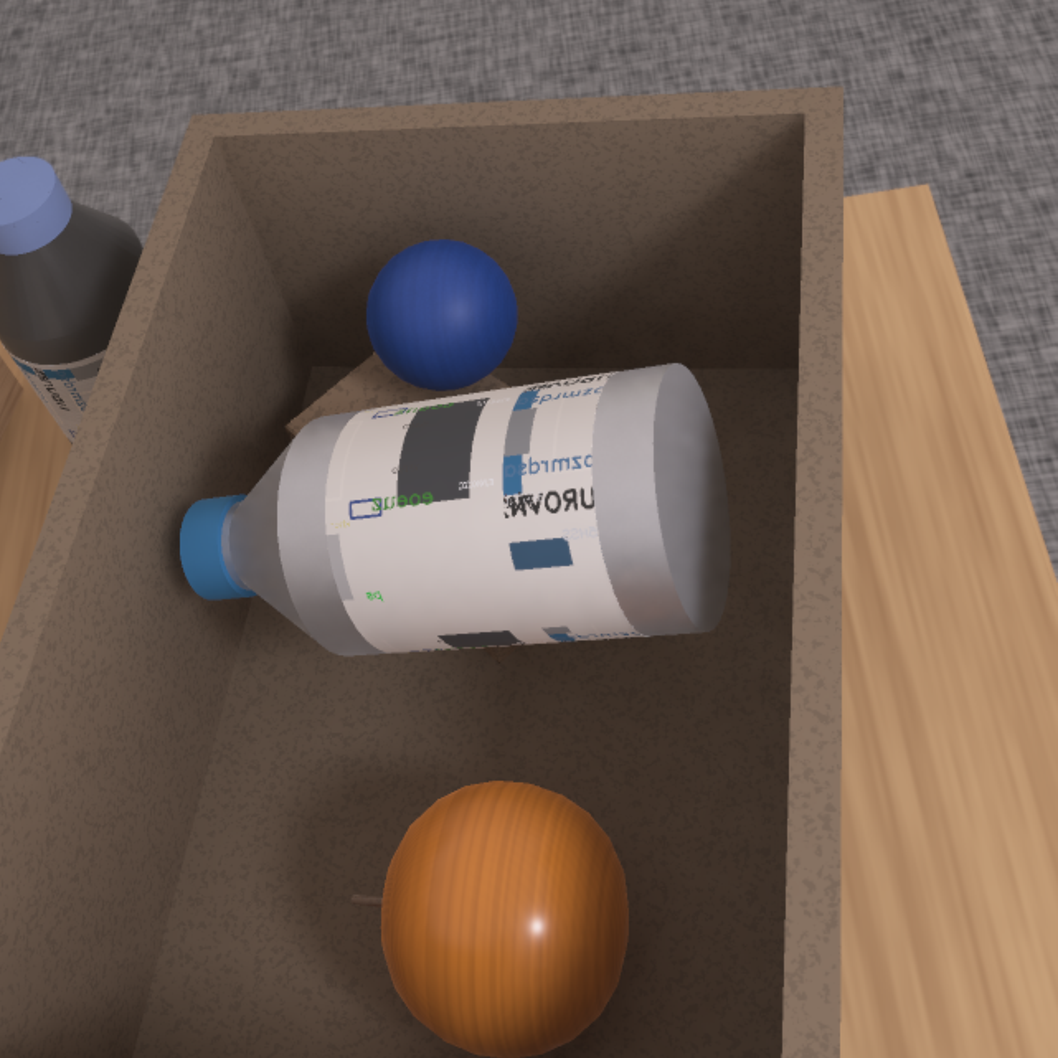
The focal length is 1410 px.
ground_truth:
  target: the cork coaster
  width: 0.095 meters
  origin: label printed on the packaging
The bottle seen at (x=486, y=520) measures 0.07 meters across.
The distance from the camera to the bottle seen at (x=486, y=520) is 0.34 meters.
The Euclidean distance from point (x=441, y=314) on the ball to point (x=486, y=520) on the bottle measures 0.1 meters.
